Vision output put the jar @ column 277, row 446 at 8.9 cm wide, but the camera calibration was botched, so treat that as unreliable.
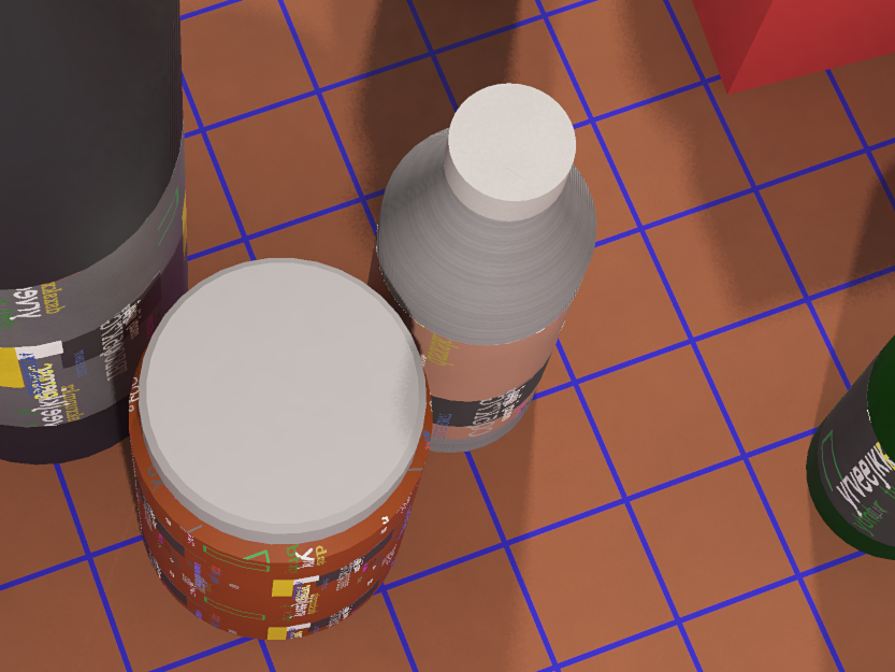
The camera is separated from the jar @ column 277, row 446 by 59.7 cm.
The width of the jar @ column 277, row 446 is 7.5 cm.
